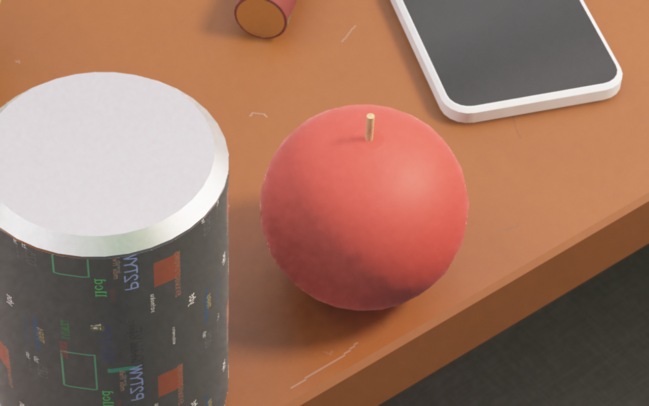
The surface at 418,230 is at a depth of 64.3 centimeters.
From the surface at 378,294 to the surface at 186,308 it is 8.9 centimeters.
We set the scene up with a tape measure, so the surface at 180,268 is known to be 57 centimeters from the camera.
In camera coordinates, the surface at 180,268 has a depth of 57 centimeters.
